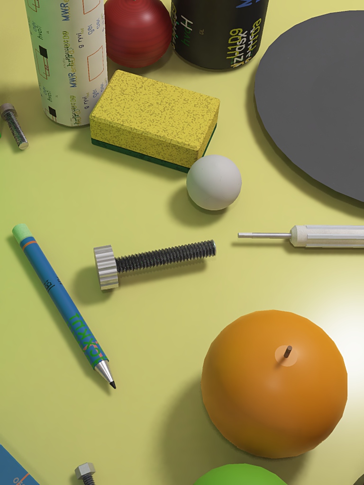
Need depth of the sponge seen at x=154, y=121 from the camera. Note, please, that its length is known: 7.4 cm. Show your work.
True size = 7.4 cm (as stated)
Edge pixels: (96, 103), (211, 138)
Apparent size = sqrt((211 - 96)^2 + (138 - 103)^2) = 120 px
Focal length ≈ 660 px
Depth = focal length * true size / apparent size = 660 * 7.4 / 120 = 40.7 cm
